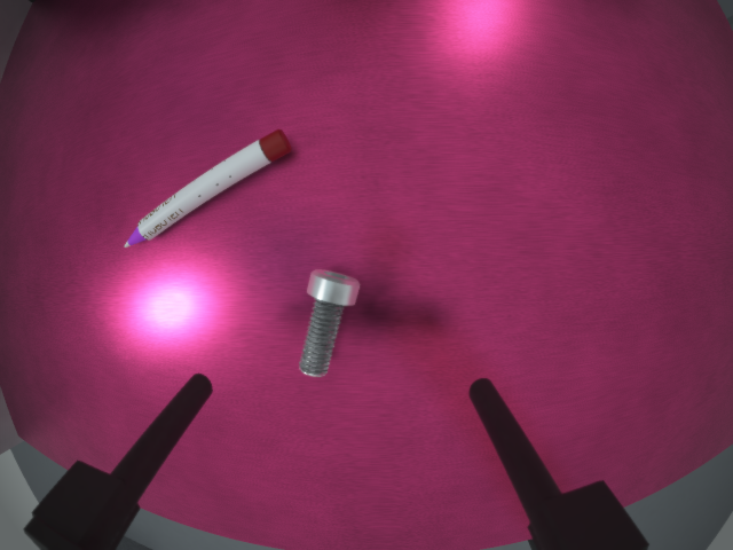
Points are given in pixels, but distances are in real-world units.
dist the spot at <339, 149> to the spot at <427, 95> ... 5.9 centimetres
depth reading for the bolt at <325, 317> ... 15 centimetres
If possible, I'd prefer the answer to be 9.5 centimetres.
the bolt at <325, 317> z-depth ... 15 centimetres
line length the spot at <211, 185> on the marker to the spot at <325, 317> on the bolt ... 9.6 centimetres
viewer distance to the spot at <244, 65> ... 15.9 centimetres
